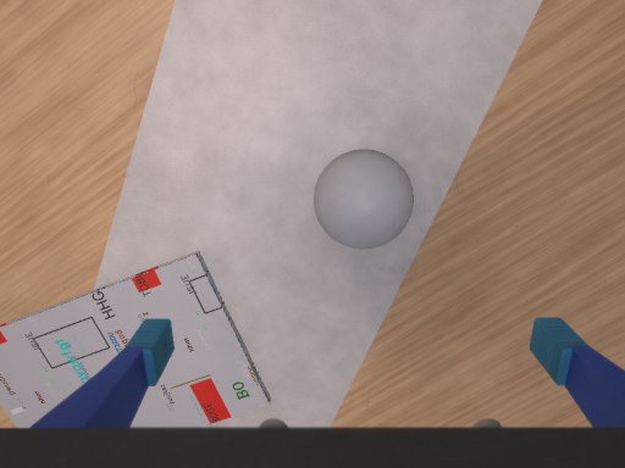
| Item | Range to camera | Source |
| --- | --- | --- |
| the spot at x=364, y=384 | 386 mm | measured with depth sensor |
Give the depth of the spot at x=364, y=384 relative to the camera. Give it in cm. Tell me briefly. The answer is 38.6 centimetres.
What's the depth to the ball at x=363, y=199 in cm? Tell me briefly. 27 centimetres from the camera.
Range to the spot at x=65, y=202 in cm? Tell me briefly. The depth is 34 centimetres.
